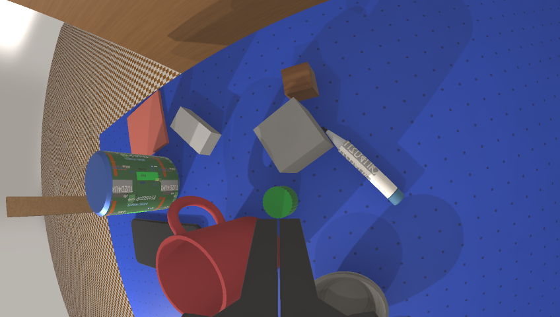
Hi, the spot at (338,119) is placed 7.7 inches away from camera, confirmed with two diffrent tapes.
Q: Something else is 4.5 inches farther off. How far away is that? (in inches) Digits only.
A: 12.2
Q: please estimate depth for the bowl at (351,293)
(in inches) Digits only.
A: 7
